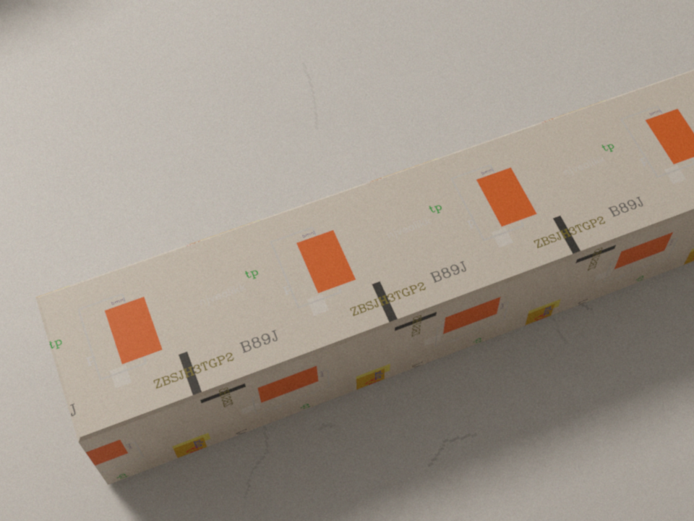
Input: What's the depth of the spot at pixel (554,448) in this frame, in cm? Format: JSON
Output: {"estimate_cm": 30}
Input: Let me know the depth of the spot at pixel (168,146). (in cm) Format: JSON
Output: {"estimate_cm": 35}
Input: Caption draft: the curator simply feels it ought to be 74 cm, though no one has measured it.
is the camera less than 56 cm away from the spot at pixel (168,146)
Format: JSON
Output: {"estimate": true}
